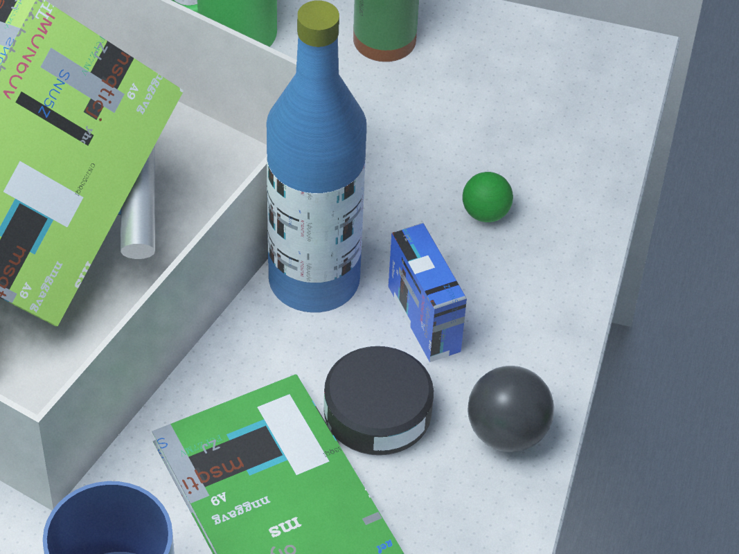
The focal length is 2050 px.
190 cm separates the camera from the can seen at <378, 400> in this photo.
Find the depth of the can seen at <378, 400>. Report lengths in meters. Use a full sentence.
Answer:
Along the camera's viewing axis, the can seen at <378, 400> is 1.9 m out.
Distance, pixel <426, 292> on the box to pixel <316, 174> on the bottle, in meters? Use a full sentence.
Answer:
Measured in 3D, the distance from pixel <426, 292> on the box to pixel <316, 174> on the bottle is 0.16 m.
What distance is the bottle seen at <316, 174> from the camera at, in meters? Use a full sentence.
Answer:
The camera is separated from the bottle seen at <316, 174> by 1.85 m.
